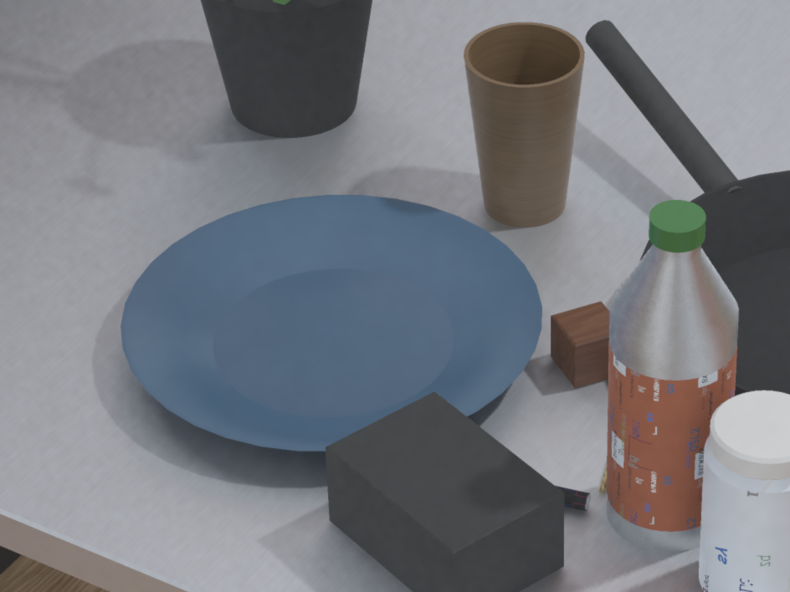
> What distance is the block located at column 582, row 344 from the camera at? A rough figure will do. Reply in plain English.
That's 177 centimetres.
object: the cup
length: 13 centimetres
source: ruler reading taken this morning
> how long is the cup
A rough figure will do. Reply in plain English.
It's 13 centimetres long.
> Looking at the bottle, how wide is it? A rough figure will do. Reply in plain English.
7 centimetres
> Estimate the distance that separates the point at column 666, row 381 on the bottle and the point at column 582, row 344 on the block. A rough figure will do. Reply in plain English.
Straight line: 18 centimetres.
